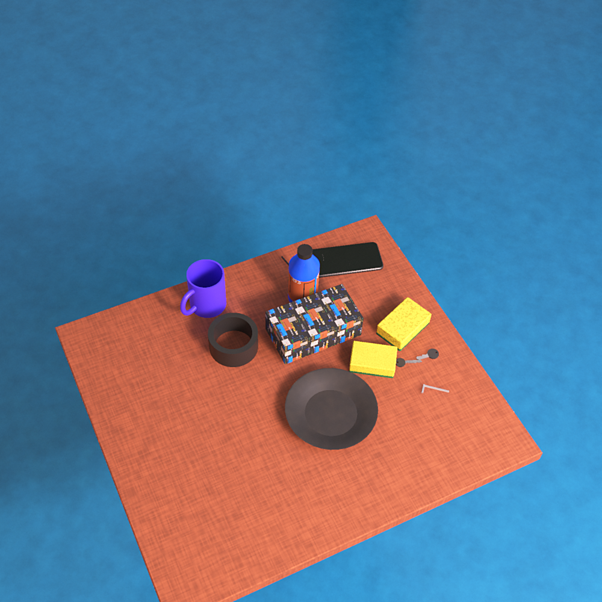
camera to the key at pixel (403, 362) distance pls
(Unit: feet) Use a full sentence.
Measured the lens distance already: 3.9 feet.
The key at pixel (403, 362) is at a depth of 3.9 feet.

